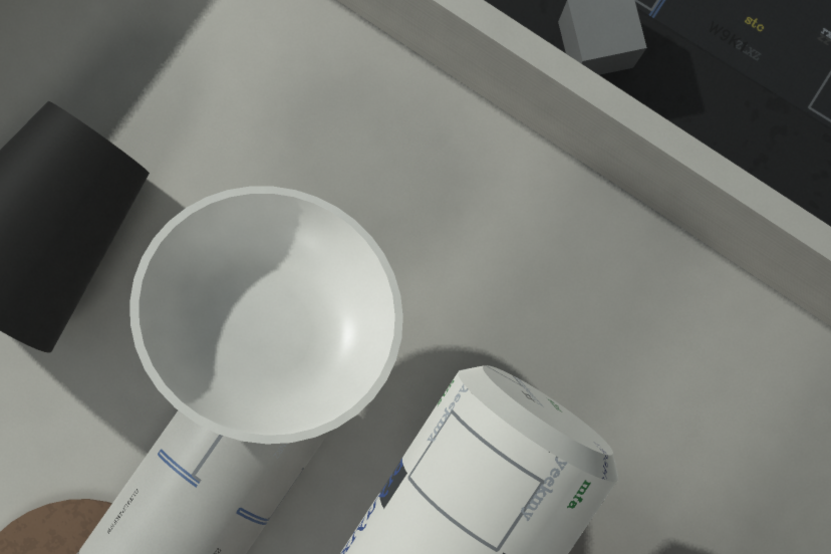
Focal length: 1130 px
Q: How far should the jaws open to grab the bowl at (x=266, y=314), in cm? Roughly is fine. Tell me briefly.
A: Maybe 10 cm.
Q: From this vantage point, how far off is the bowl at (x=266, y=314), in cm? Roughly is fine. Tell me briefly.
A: Around 42 cm.
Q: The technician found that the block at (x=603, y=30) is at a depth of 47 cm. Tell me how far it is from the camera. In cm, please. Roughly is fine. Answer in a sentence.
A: It's 47 cm away.
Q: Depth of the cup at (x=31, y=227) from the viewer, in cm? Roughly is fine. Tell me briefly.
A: 42 cm.
